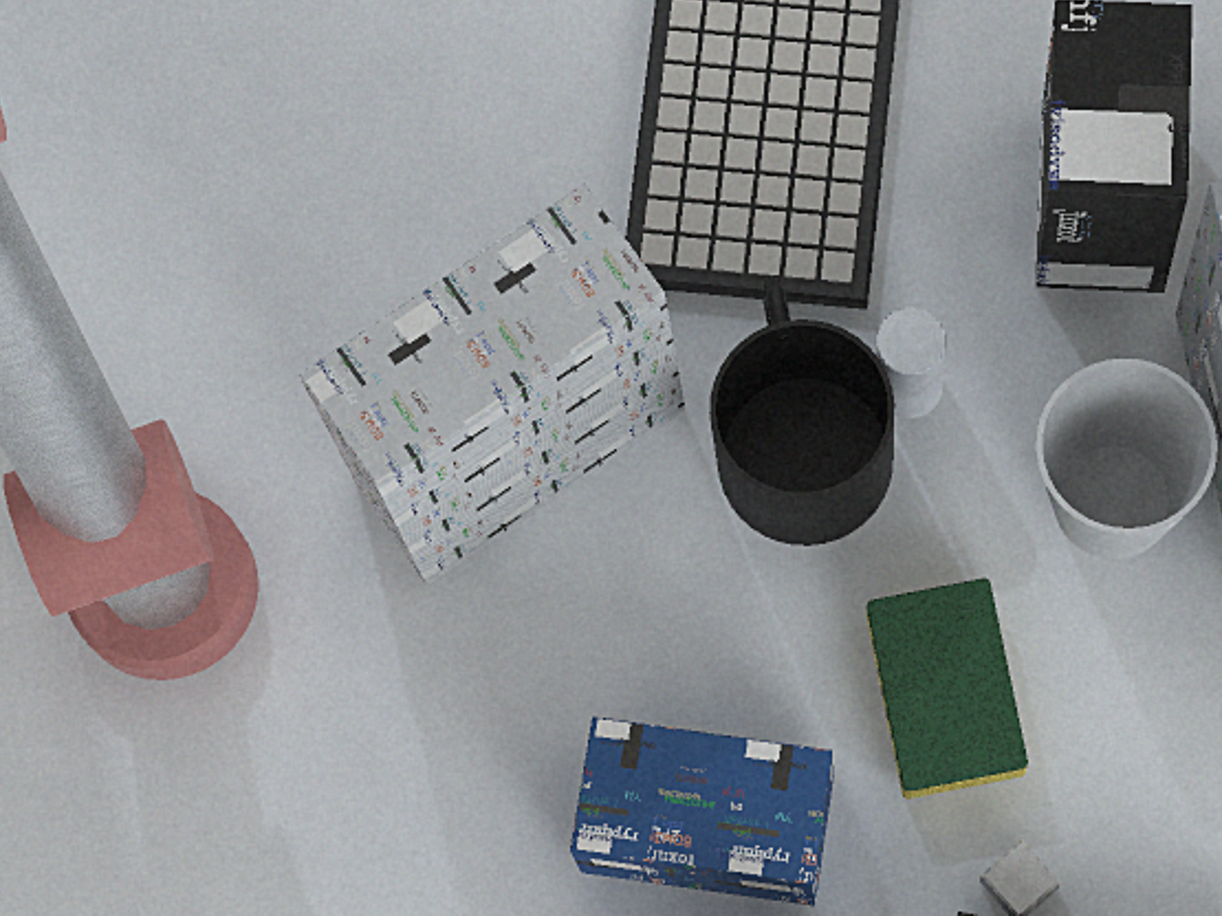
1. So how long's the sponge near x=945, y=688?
0.3 feet.
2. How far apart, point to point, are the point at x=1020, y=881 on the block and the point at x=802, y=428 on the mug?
0.9 feet.
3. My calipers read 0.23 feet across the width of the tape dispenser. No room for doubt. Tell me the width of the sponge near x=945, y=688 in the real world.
0.2 feet.
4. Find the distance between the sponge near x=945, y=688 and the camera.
6.4 feet.
